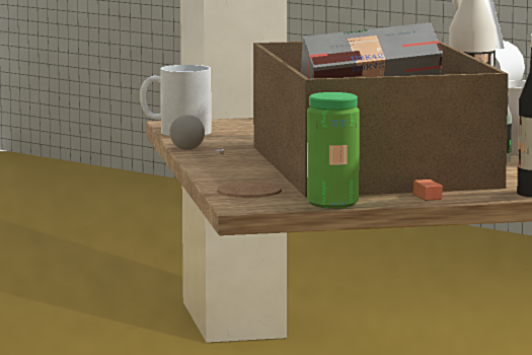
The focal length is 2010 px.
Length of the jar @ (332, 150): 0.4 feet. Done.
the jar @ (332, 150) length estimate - 0.4 feet
